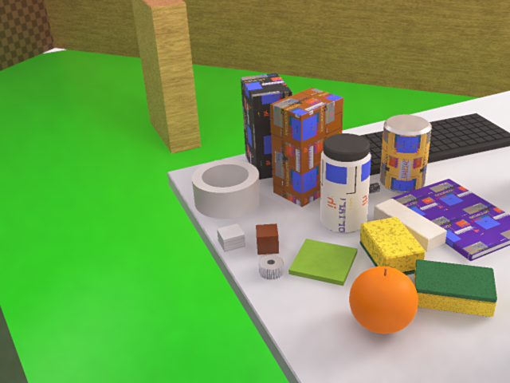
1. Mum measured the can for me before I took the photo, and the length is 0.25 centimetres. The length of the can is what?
It looks closer to 12.5 centimetres, so I'd double-check that 0.25 centimetres.
